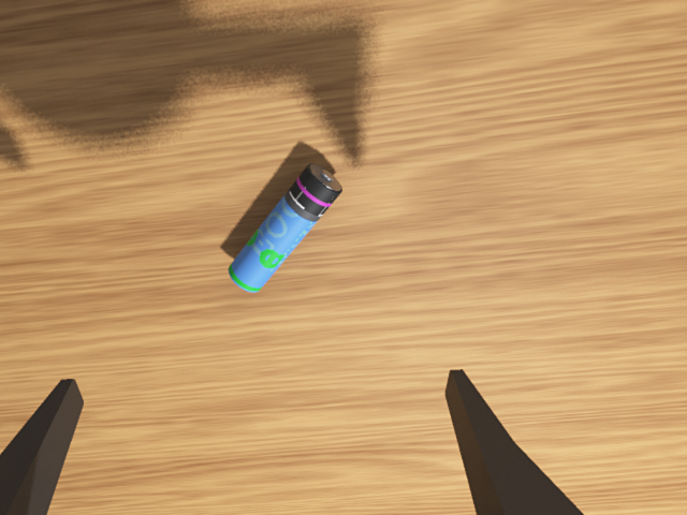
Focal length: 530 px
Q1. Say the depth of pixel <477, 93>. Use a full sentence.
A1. The distance from the camera to pixel <477, 93> is 17 centimetres.

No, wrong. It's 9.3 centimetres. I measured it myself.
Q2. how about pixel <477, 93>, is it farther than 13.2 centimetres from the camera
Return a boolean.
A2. False

